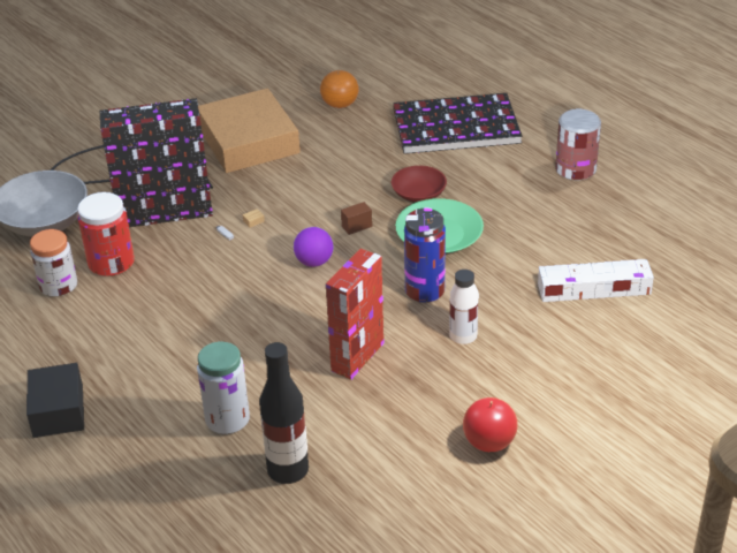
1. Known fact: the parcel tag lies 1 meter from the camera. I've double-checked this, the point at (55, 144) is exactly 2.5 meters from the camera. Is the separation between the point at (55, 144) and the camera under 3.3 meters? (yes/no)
Yes
